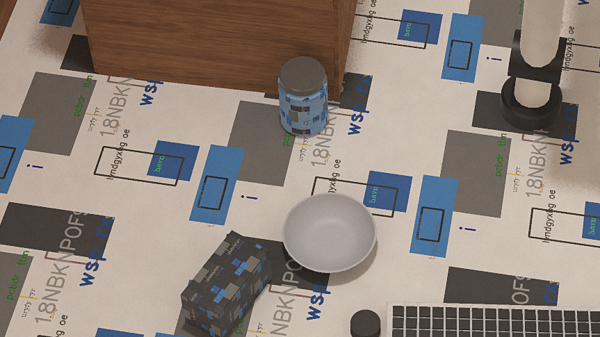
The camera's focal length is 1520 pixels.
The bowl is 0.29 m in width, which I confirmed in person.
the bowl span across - 0.29 m.
